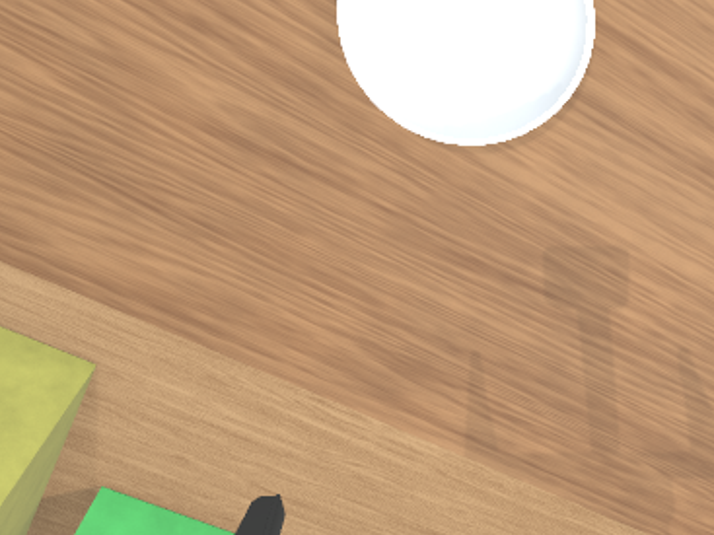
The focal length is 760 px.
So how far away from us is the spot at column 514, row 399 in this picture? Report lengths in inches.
17.5 in or so.
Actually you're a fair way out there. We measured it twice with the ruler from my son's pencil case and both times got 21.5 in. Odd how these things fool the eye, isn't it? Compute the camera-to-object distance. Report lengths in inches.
21.5 in.
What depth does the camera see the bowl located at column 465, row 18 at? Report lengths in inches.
It's 15.1 in away.
